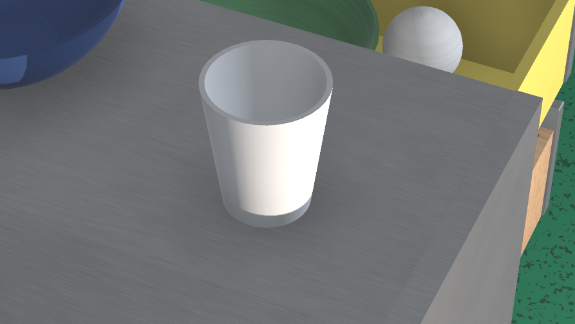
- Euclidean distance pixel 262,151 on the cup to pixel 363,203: 9 cm.
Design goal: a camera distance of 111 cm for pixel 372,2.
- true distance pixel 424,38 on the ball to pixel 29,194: 34 cm.
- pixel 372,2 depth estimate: 120 cm.
